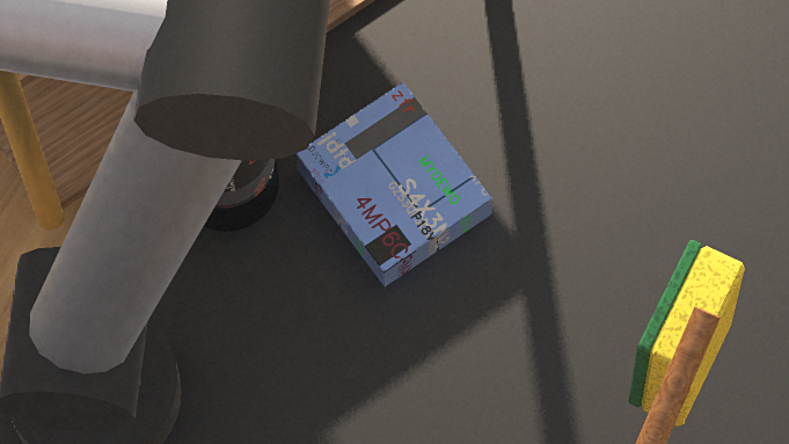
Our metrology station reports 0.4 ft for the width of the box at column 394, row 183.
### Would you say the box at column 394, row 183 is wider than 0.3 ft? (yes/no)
yes

